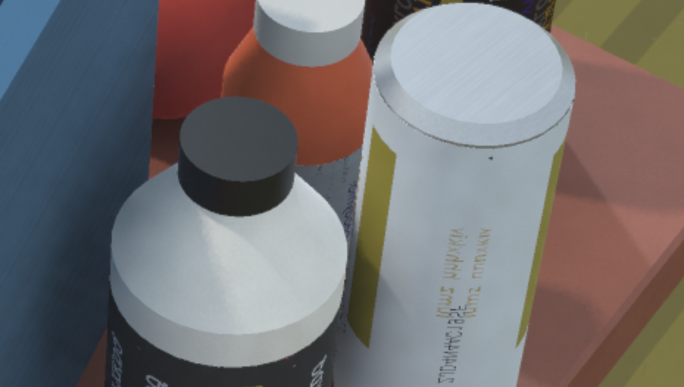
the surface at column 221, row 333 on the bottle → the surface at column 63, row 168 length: 6.1 cm
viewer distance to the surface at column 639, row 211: 94.6 cm
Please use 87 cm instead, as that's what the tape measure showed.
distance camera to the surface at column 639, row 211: 87 cm
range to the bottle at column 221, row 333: 71.4 cm
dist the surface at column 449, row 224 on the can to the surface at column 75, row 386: 12.9 cm
